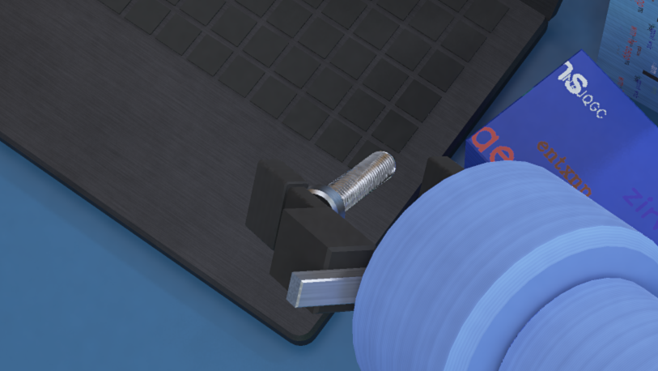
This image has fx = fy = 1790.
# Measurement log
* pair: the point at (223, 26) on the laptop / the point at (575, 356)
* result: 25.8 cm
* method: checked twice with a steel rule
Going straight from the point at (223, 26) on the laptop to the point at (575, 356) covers 25.8 cm.
